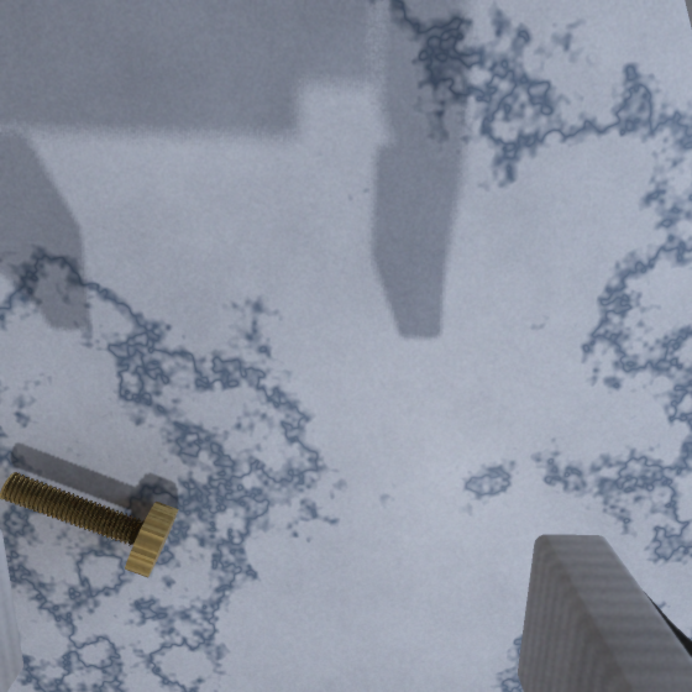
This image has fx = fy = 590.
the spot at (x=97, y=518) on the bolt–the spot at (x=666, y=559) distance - 7 in
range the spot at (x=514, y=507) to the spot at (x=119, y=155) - 6 in
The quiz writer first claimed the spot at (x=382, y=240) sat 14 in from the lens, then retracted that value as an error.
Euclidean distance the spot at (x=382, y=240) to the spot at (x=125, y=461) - 4 in
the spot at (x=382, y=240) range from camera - 6 in
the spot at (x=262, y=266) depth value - 6 in
